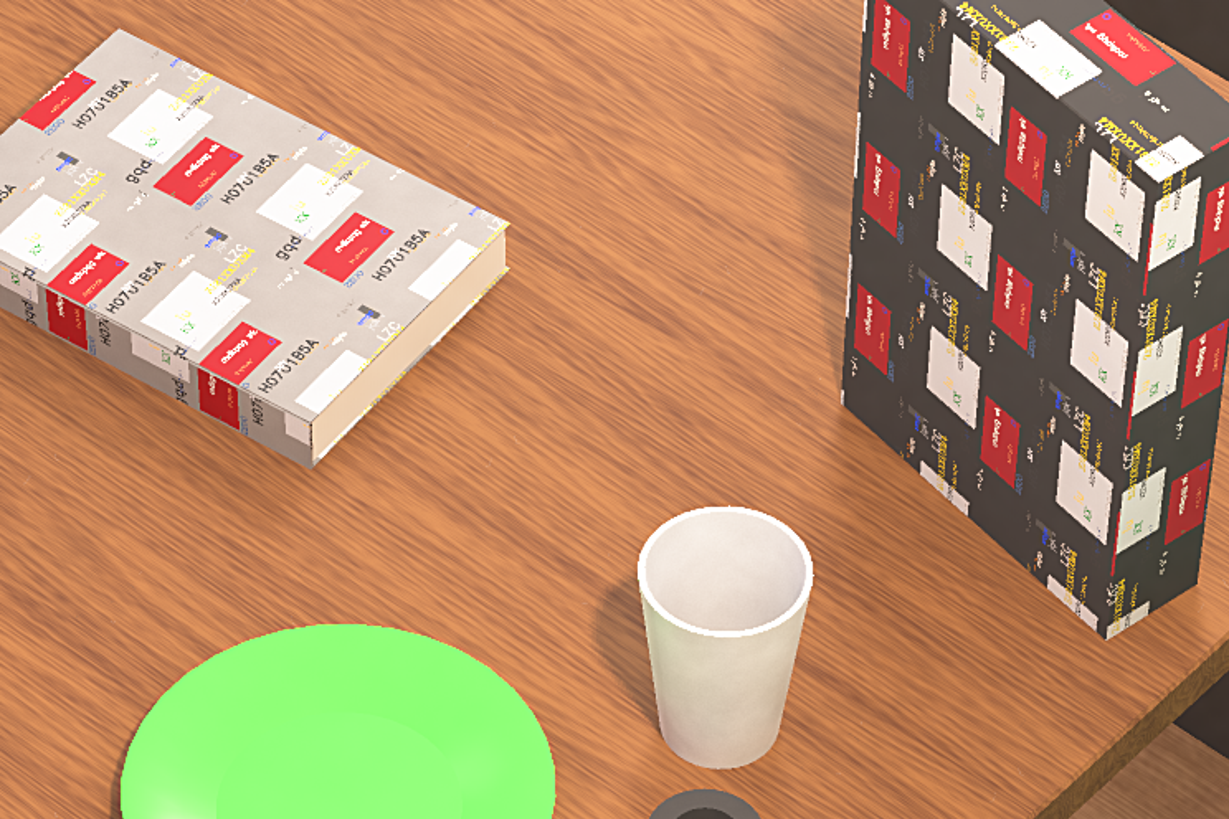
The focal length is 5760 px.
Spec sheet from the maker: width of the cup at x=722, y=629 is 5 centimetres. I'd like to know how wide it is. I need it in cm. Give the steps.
Actual size ≈ 5.0 cm (as stated)
So the width is 5.0 cm.
